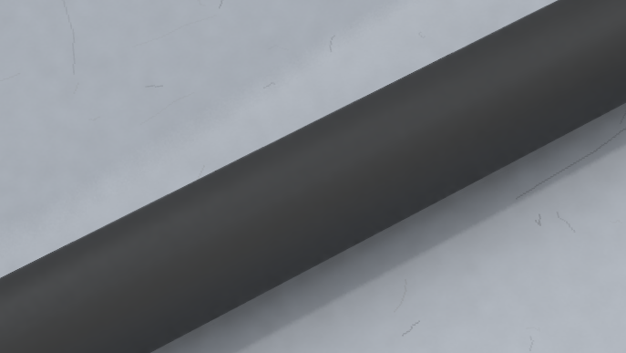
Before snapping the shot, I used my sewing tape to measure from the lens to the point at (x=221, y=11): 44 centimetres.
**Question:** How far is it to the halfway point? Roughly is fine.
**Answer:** 22 centimetres

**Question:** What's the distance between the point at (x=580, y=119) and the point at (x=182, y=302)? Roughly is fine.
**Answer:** 9 centimetres

